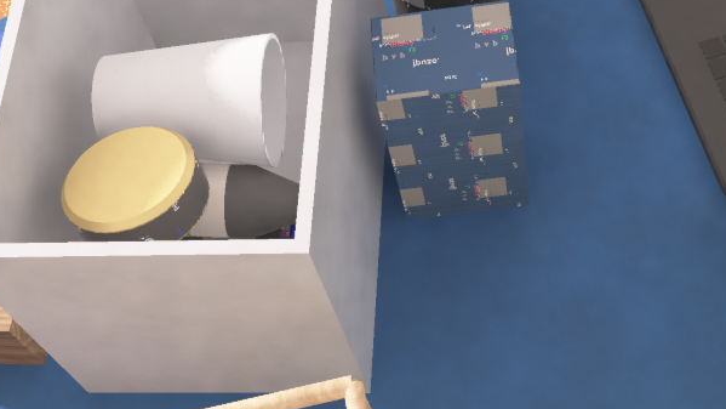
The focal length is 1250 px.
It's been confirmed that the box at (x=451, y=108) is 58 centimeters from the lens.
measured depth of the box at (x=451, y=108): 58 centimeters.
